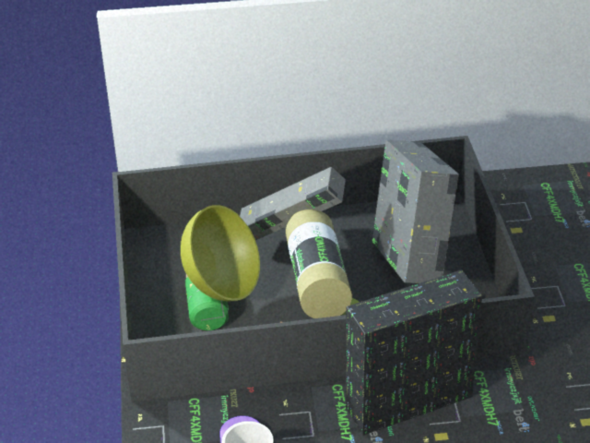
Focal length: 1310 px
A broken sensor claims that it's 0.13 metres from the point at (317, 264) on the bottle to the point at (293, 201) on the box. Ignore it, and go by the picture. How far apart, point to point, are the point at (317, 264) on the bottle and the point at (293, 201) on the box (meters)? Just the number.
0.16
